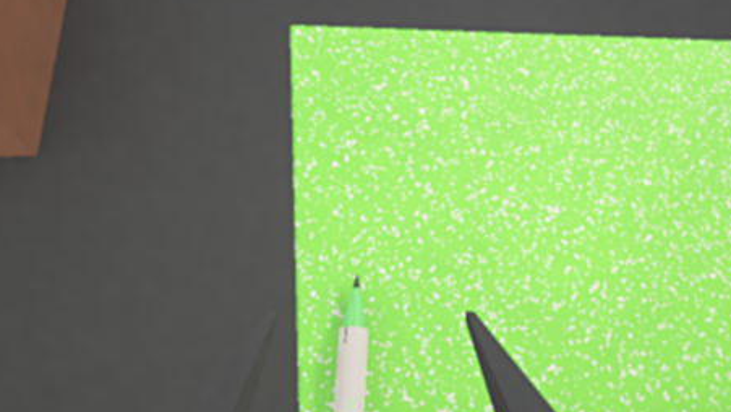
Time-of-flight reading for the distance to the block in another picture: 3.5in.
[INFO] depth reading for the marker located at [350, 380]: 10.4in.
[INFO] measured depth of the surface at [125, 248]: 43.9in.
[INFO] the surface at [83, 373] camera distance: 39.6in.
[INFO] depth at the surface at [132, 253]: 43.8in.
